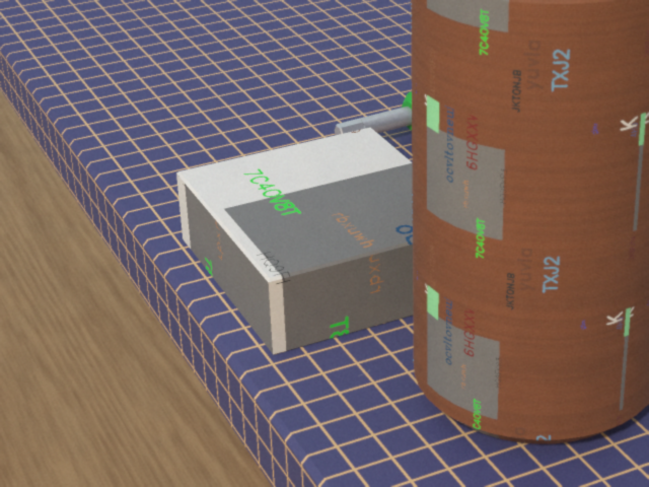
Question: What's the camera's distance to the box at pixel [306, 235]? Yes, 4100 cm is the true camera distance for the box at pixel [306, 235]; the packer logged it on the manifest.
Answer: Roughly 47 cm. The 4100 cm figure must have the wrong number or unit.

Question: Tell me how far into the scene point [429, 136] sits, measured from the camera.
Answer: 39 cm

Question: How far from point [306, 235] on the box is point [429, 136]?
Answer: 9 cm

